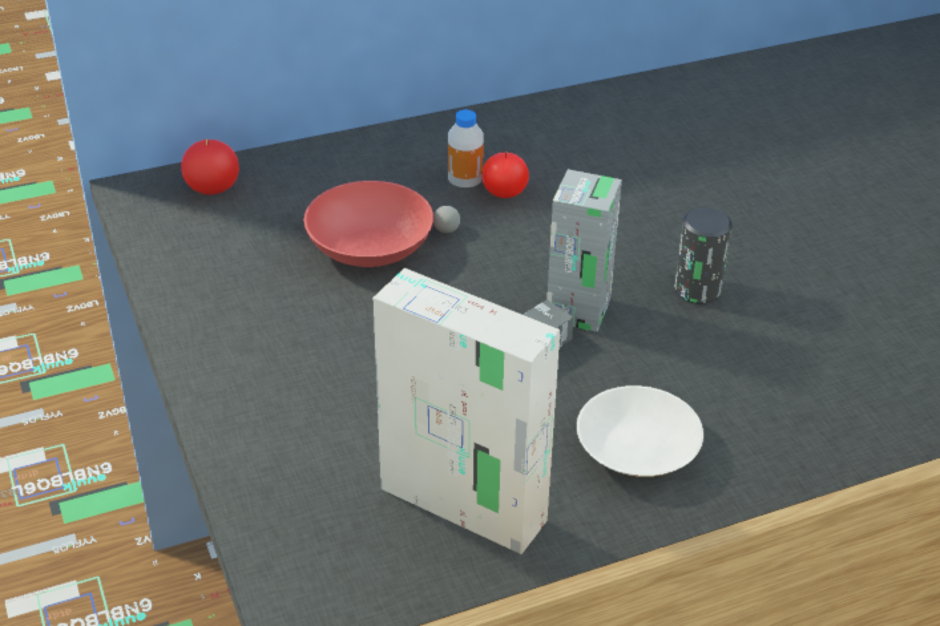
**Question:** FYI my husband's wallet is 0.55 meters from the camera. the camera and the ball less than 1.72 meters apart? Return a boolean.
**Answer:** False

